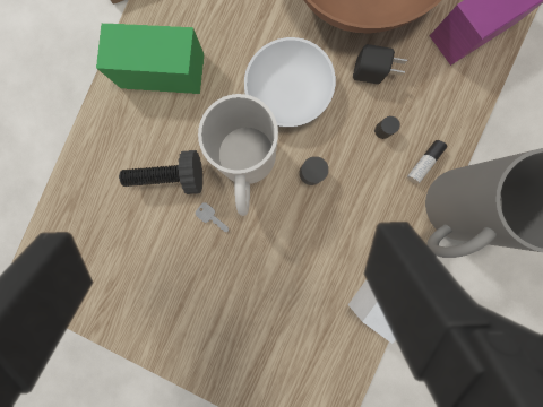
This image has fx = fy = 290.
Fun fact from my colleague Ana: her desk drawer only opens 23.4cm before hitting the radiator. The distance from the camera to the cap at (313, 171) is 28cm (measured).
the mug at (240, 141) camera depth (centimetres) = 30.1
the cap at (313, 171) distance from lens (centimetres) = 28
